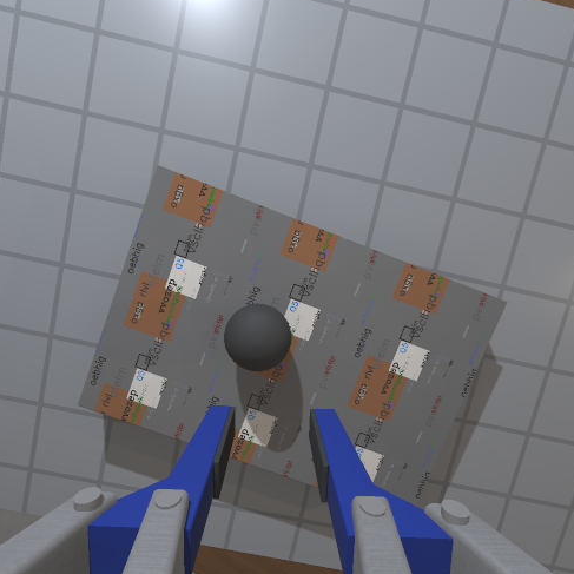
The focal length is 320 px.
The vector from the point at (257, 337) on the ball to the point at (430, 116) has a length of 20.3 cm.
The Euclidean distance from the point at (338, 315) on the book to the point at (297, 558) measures 20.9 cm.
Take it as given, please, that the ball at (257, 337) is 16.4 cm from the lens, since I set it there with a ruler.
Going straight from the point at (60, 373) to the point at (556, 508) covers 39.5 cm.
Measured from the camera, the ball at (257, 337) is 16.4 cm away.
